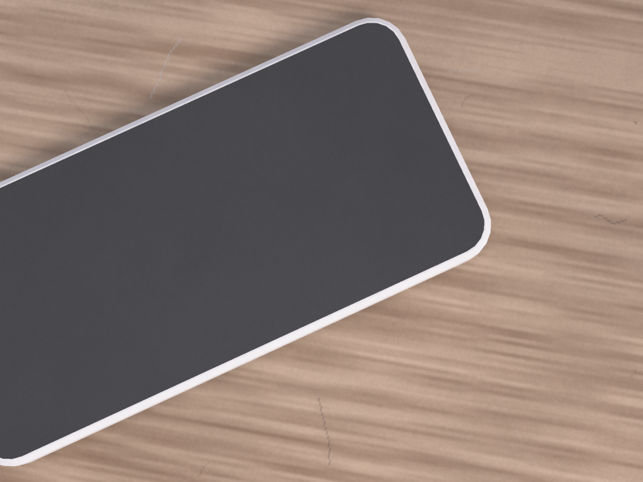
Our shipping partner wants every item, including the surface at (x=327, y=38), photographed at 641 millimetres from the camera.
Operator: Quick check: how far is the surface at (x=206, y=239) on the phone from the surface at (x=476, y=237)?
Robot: Around 76 millimetres
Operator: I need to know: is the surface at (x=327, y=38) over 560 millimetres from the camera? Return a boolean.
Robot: False
